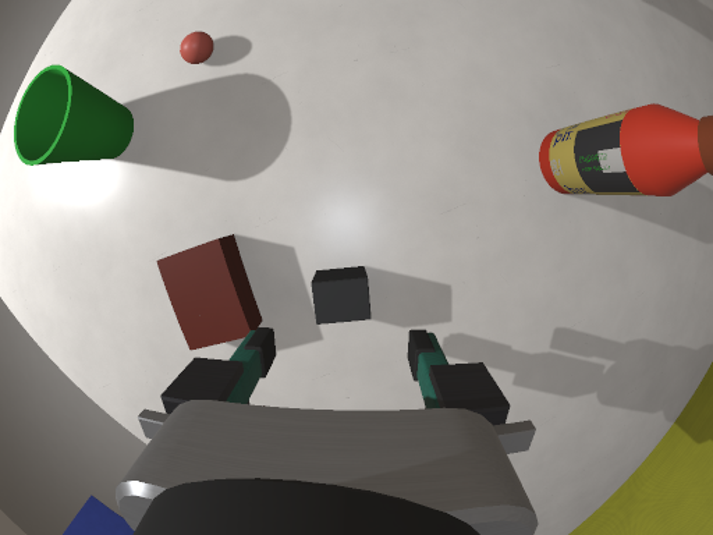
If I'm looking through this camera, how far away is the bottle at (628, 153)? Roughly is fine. roughly 0.13 meters
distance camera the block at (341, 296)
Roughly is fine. roughly 0.2 meters
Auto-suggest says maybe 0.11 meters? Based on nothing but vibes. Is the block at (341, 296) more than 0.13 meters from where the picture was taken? yes
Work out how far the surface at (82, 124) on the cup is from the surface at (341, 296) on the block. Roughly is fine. roughly 0.2 meters
